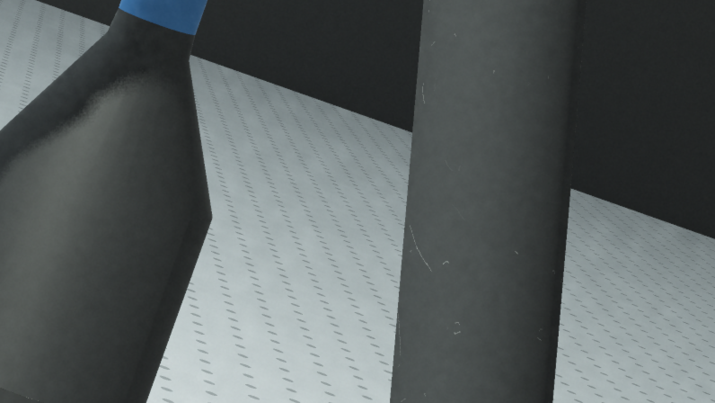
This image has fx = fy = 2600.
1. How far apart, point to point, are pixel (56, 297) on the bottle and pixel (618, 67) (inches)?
139.1 inches.
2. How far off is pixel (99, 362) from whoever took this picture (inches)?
37 inches.
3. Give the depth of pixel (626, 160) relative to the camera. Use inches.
174.8 inches.
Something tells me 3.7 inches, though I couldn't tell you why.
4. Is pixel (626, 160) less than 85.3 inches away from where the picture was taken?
No.
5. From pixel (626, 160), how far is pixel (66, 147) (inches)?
139.8 inches.
